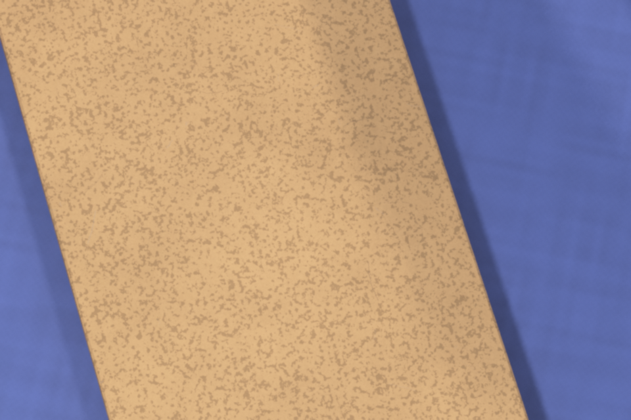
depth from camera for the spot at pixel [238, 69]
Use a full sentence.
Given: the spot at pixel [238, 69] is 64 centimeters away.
The camera sees the spot at pixel [238, 69] at a depth of 64 centimeters.
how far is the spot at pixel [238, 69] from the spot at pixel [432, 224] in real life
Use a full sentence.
From the spot at pixel [432, 224] to the spot at pixel [238, 69] it is 6.5 centimeters.
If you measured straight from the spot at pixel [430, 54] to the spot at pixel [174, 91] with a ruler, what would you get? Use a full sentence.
Going straight from the spot at pixel [430, 54] to the spot at pixel [174, 91] covers 7.3 centimeters.
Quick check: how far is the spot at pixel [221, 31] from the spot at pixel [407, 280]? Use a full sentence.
The segment joining the spot at pixel [221, 31] and the spot at pixel [407, 280] has a length of 8.3 centimeters.
